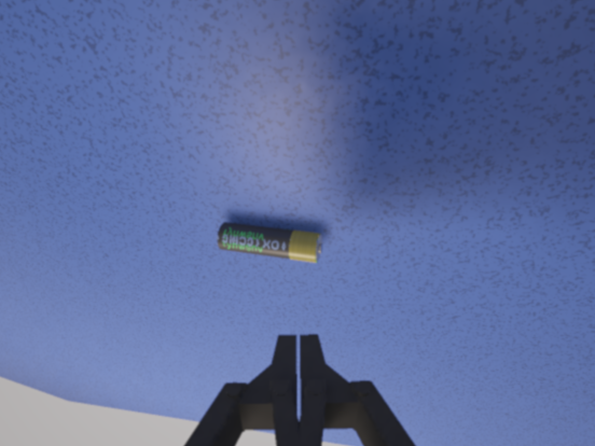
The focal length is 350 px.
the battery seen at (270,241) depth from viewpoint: 163 mm.
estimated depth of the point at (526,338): 199 mm.
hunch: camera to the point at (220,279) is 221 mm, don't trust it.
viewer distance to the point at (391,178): 130 mm.
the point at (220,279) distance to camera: 234 mm.
